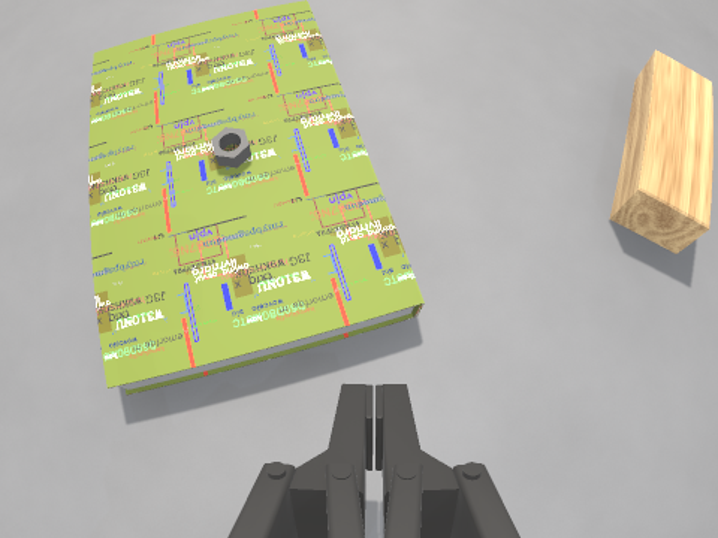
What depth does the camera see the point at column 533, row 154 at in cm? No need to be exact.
25 centimetres

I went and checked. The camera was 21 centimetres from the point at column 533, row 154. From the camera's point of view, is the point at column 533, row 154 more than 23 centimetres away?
no

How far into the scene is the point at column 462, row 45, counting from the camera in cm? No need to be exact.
23 centimetres

